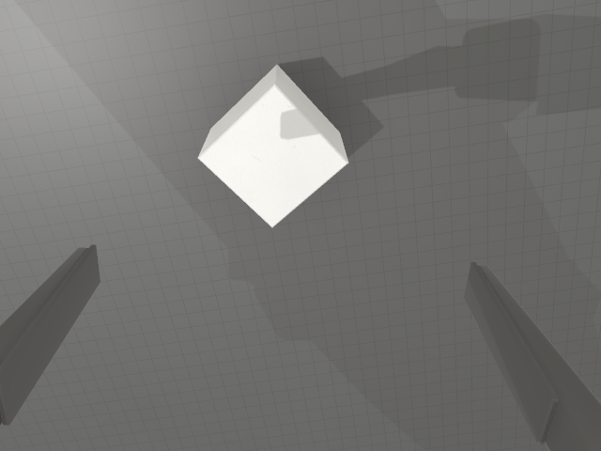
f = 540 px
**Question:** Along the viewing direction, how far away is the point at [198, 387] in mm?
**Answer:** The scene depth at the point at [198, 387] is 307mm.

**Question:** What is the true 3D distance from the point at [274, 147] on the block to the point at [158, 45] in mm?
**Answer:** The straight-line distance between the point at [274, 147] on the block and the point at [158, 45] is 70mm.

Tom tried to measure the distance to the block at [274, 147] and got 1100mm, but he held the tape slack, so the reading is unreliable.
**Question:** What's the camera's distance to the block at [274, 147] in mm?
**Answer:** The camera is separated from the block at [274, 147] by 202mm.

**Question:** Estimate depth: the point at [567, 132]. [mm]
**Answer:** Along the camera's viewing axis, the point at [567, 132] is 244mm out.

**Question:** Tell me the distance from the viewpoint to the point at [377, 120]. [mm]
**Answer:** The range from the camera to the point at [377, 120] is 240mm.

